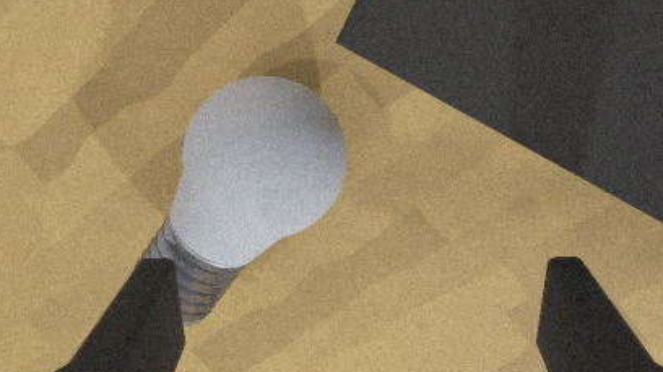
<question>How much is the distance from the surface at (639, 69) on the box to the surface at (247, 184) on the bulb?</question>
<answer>8.6 centimetres</answer>
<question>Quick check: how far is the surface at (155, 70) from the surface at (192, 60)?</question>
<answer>1.2 centimetres</answer>
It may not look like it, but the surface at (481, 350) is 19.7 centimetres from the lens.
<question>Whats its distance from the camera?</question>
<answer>19.7 centimetres</answer>
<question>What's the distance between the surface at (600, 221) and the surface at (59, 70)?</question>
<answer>16.4 centimetres</answer>
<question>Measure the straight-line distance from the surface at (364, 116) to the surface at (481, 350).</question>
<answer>8.3 centimetres</answer>
